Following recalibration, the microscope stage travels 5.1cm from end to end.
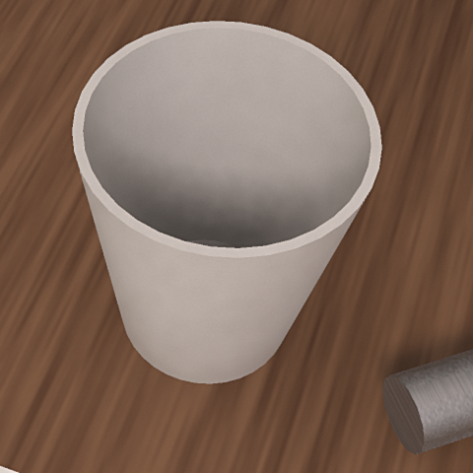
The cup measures 8.4cm across.
